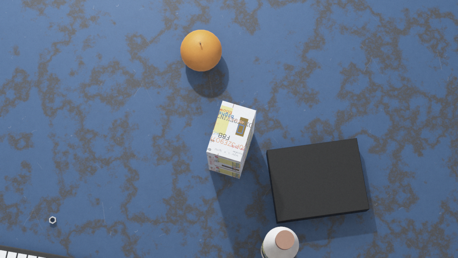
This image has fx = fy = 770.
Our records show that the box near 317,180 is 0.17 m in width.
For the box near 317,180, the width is 0.17 m.
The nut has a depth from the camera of 1.42 m.
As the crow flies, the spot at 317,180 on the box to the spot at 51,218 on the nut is 0.49 m.
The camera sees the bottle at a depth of 1.19 m.
